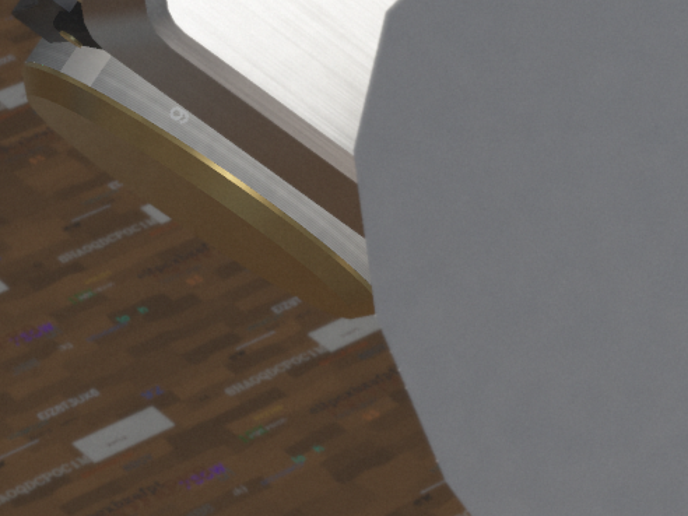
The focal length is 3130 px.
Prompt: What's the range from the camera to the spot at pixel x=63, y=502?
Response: Approximately 78 inches

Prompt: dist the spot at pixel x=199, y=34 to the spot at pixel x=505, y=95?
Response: Approximately 5.9 inches

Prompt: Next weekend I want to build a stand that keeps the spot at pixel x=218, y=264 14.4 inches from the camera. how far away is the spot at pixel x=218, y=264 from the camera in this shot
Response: Approximately 86.6 inches

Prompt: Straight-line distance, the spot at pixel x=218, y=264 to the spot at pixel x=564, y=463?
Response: Approximately 74.2 inches

